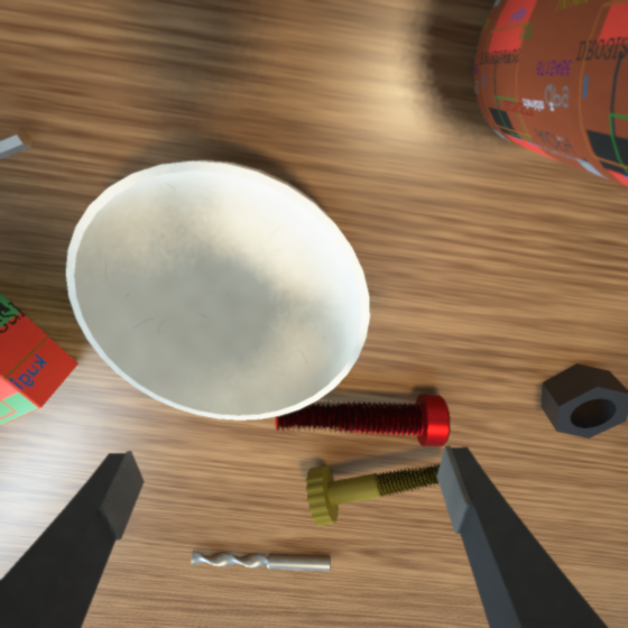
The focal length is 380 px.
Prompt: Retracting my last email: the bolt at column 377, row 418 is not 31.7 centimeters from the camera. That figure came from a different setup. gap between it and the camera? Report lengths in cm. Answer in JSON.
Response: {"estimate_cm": 22.7}

